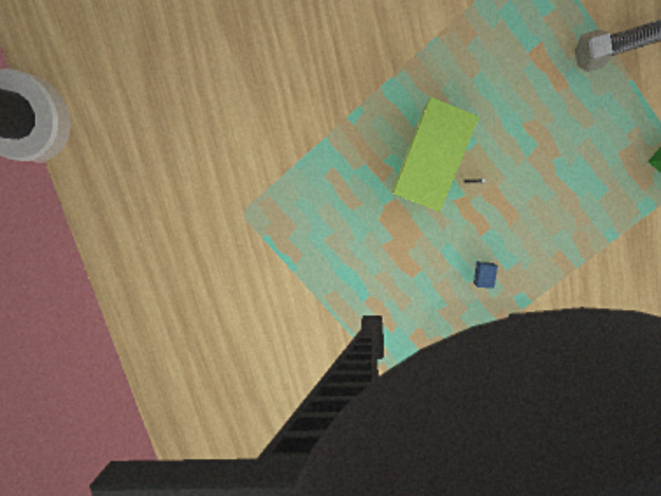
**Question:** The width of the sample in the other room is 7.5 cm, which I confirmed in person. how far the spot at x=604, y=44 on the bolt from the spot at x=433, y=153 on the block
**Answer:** 19.5 cm

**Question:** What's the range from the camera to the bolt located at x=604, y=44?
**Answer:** 36.7 cm

